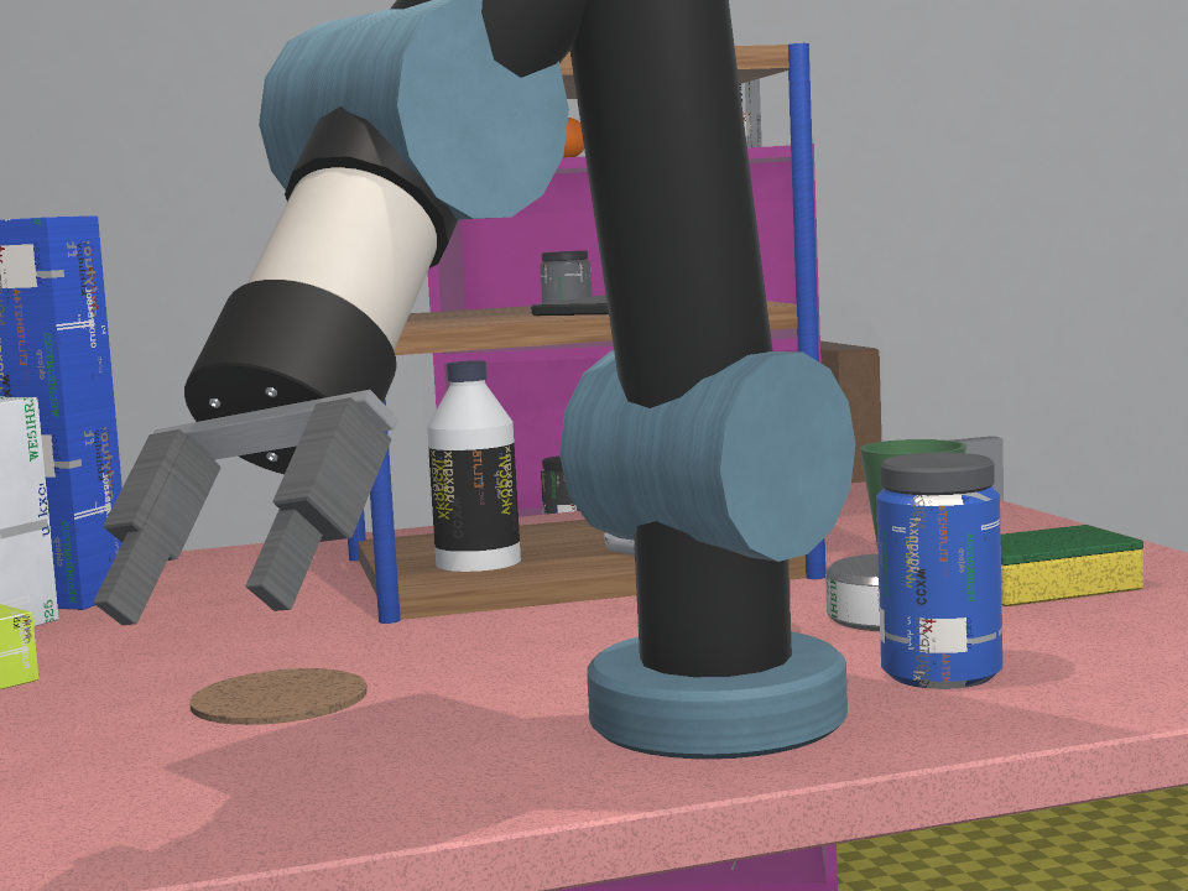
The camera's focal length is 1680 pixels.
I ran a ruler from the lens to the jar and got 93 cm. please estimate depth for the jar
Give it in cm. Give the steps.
Depth ≈ 93.0 cm (given)
There's nothing to calculate: the depth is 93.0 cm.
